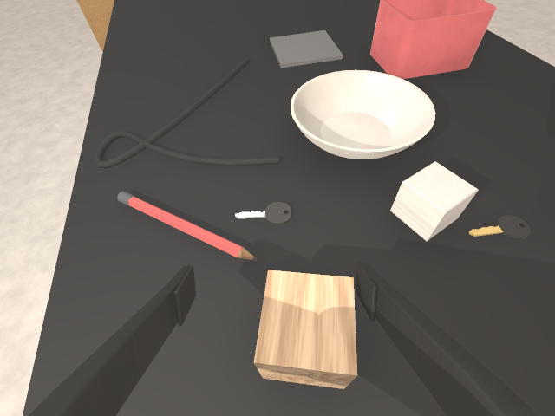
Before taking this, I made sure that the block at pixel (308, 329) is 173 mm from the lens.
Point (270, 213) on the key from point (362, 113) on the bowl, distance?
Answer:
198 mm
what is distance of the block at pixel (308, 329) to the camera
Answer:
173 mm
